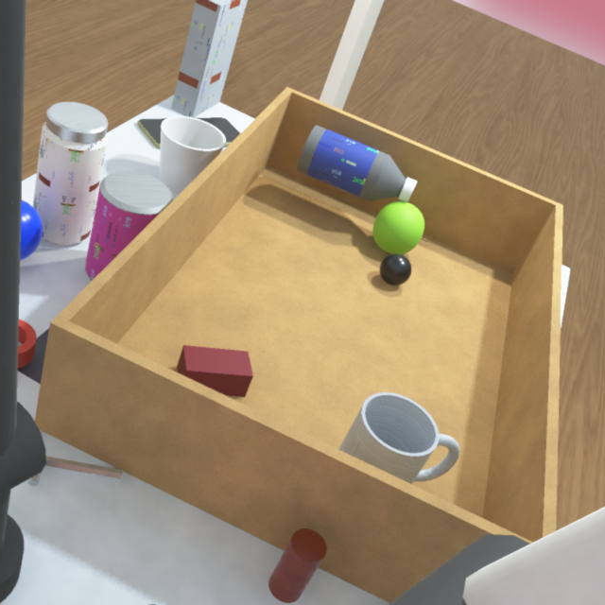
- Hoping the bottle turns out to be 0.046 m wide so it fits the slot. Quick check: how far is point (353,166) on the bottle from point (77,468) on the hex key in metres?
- 0.539 m.
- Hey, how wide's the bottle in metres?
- 0.062 m.
